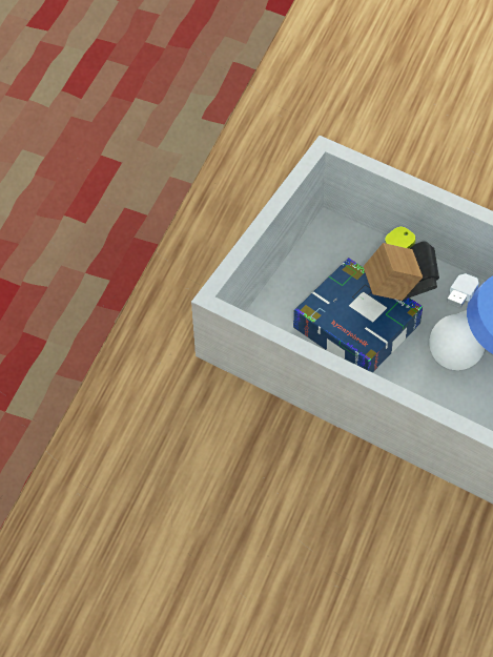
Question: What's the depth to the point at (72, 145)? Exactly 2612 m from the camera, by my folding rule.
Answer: I think there's been a mix-up: it looks like 2612 mm, not 2612 m.

